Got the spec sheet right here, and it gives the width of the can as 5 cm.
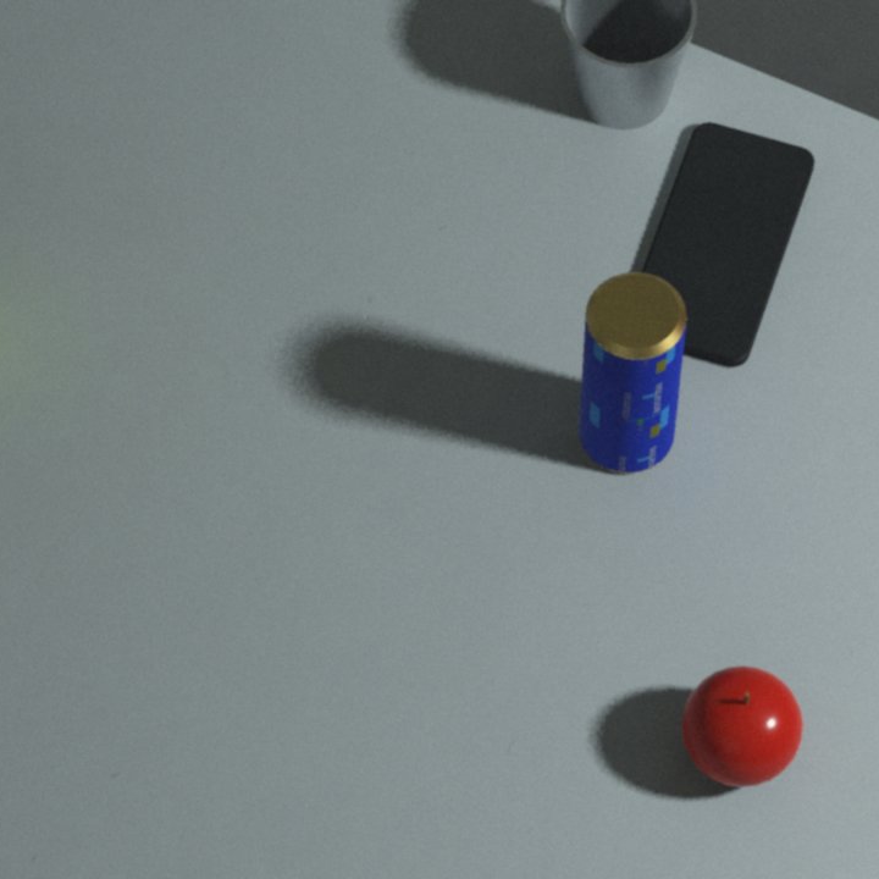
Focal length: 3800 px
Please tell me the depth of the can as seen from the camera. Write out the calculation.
Physical size ≈ 5.0 cm (your figure)
Edge pixels: (583, 370), (680, 375)
Size in the image = √((680 - 583)² + (375 - 370)²) = 97 px
Distance from the camera = focal length × physical size / size in the image = 3800 × 5.0 / 97 = 195.9 cm
